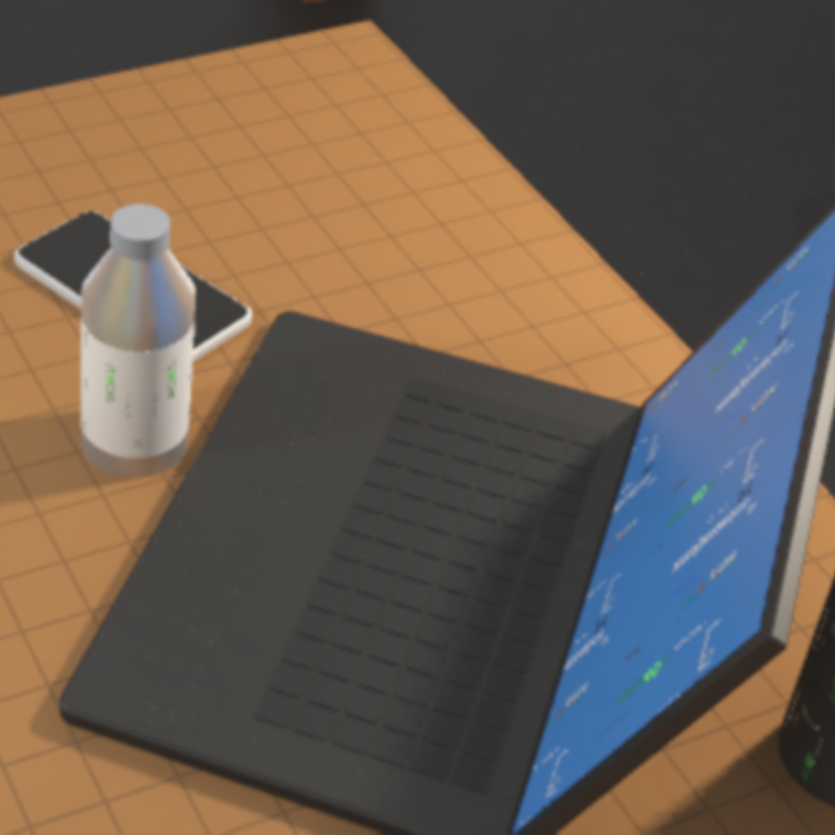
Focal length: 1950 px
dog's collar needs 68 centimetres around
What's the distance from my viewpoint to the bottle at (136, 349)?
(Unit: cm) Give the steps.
Actual size ≈ 5.7 cm
Endpoints: (81, 340), (191, 340)
Size in the image = 191 - 81 = 110 px
Distance from the camera = focal length × actual size / size in the image = 1950 × 5.7 / 110 = 101.0 cm
